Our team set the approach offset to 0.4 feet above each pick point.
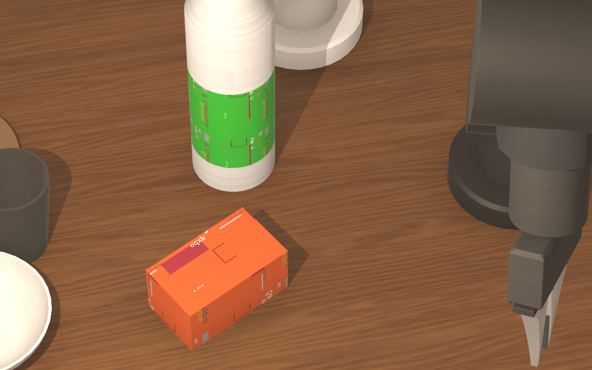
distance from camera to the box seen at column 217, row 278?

around 5.7 feet

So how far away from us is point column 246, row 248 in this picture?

around 5.8 feet

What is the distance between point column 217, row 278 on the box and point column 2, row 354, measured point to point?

around 0.7 feet

